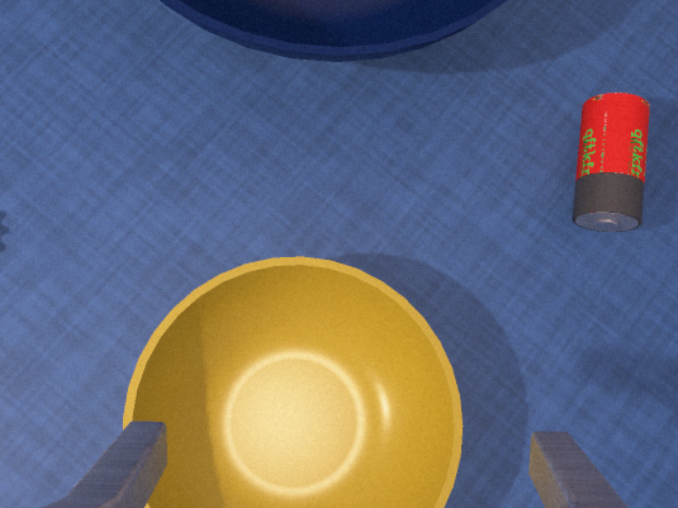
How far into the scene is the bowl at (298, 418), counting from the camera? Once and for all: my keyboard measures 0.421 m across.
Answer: 0.269 m
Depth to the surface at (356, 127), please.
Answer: 0.301 m
